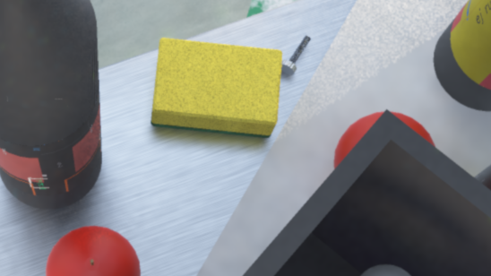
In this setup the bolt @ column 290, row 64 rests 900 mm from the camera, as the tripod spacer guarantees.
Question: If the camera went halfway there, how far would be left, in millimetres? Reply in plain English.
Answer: Going by the figure you gave, it's 450 millimeters.

